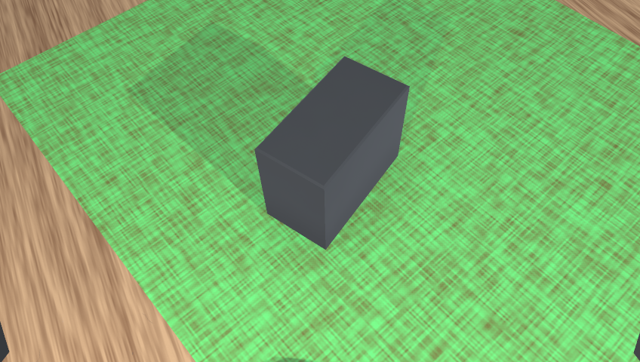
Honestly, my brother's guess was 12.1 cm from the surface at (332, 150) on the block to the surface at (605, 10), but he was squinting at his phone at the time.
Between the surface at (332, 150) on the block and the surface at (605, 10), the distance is 34.4 cm.
